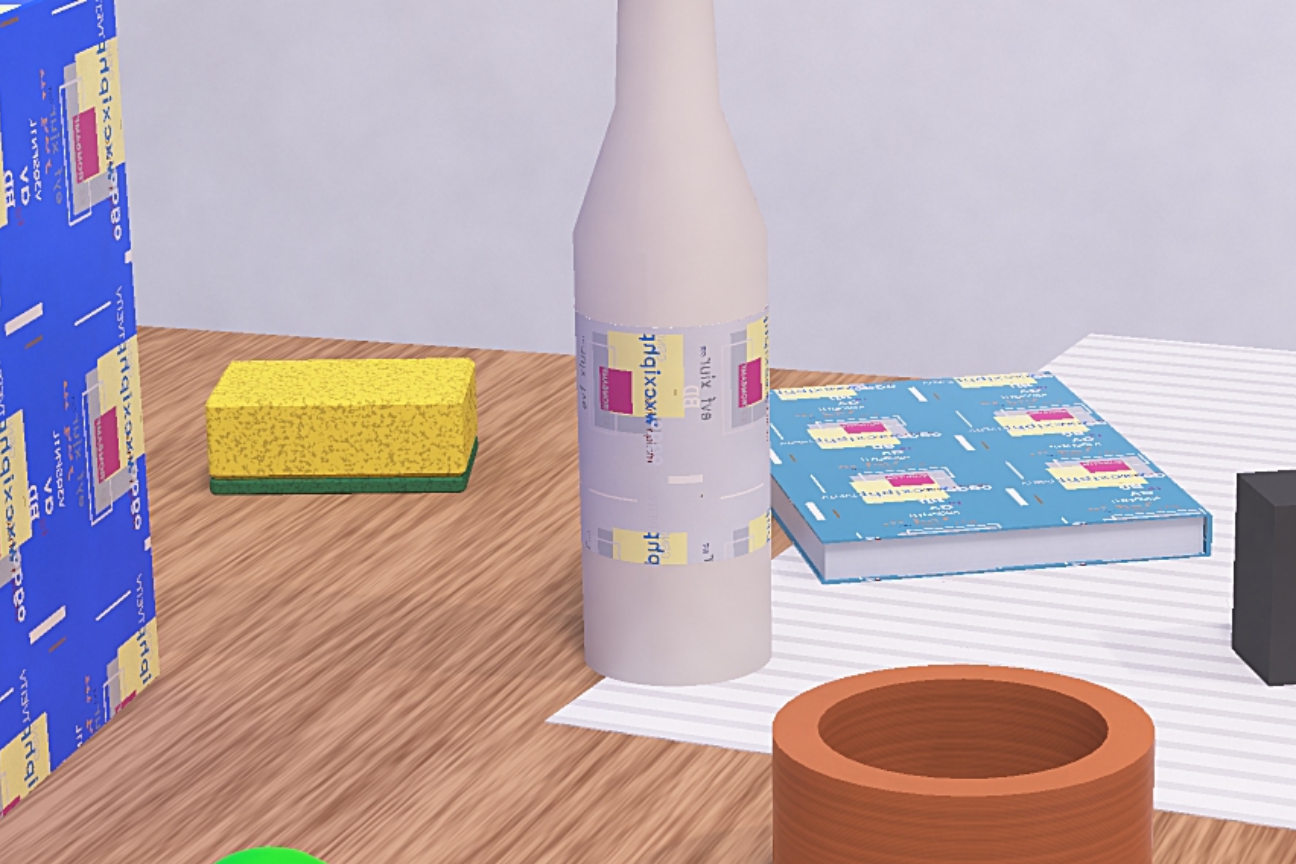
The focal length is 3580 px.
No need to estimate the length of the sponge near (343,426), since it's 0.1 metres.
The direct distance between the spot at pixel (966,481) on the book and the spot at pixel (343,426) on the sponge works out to 0.23 metres.
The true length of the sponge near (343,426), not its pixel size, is 0.1 metres.
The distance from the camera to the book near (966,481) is 1.28 metres.
